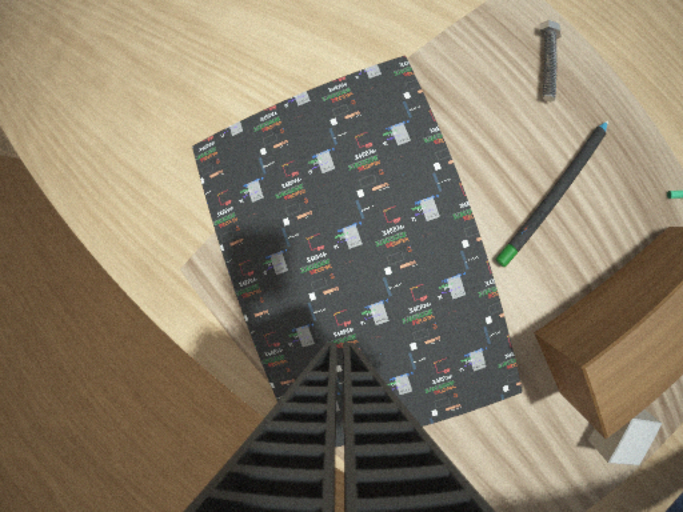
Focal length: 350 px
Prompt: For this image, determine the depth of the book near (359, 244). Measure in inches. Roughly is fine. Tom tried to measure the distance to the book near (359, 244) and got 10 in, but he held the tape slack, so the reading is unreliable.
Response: 9 in.

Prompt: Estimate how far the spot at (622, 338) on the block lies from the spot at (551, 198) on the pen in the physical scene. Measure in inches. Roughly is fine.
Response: 4 in.

